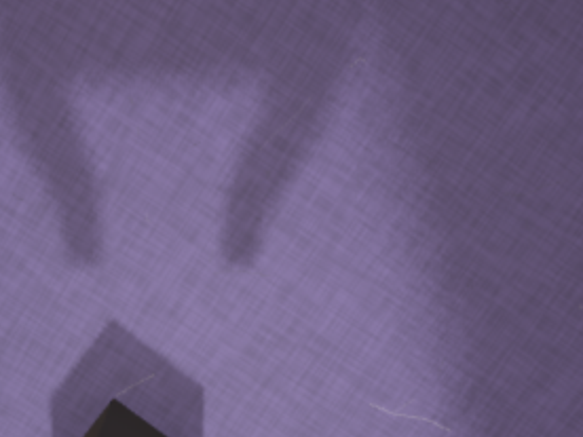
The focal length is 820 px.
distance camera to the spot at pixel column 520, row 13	25.4 cm
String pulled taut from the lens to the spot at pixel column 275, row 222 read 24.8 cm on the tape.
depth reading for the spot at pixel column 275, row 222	24.8 cm
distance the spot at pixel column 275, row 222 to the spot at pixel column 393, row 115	4.7 cm
